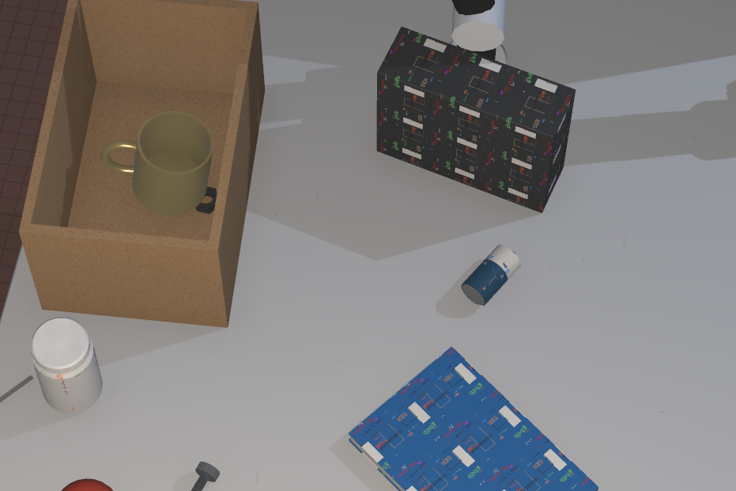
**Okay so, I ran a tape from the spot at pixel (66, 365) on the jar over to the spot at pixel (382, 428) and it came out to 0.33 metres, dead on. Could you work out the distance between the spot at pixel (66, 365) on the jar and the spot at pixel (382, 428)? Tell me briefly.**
It's 0.33 metres.

